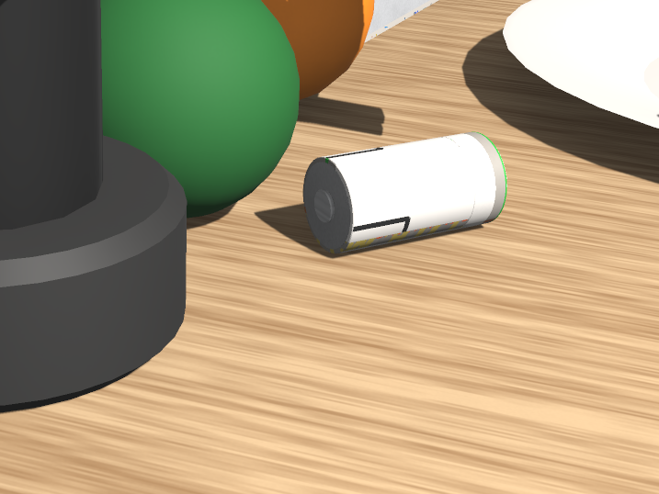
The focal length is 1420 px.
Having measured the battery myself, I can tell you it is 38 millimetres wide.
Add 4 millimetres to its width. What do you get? 42 millimetres
